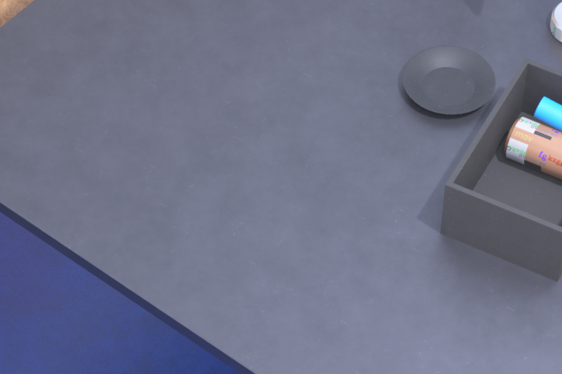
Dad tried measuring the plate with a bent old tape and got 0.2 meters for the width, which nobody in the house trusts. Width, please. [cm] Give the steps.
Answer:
Distance from the camera ≈ 374.5 cm
Endpoints: (403, 79), (495, 79)
Size in pixels = 495 - 403 = 92 px
Focal length ≈ 2280 px
Physical size = distance from the camera × size in pixels / focal length = 374.5 × 92 / 2280 = 15.1 cm
